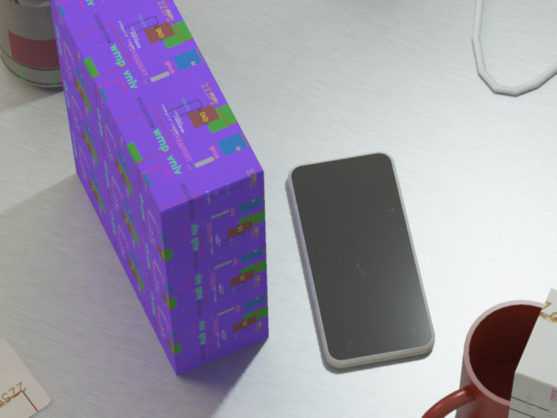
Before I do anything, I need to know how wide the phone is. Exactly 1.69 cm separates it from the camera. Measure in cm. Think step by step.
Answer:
1.69 cm can't be right, so I'll go by the picture.
Distance ≈ 169.2 cm
Edge pixels: (306, 270), (414, 247)
Size in the image = √((414 - 306)² + (270 - 247)²) = 110 px
Focal length ≈ 2750 px
True size = distance · size in the image / focal length = 169.2 · 110 / 2750 = 6.8 cm
